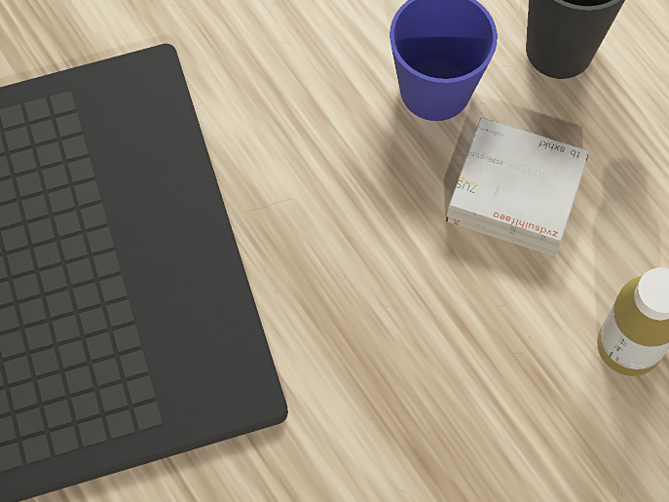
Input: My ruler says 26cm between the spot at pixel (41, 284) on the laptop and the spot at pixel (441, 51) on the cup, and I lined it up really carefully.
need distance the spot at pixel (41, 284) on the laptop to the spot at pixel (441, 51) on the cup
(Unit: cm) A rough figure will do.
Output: 26cm
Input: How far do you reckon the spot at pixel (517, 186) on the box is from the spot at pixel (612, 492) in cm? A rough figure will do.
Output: Around 17cm
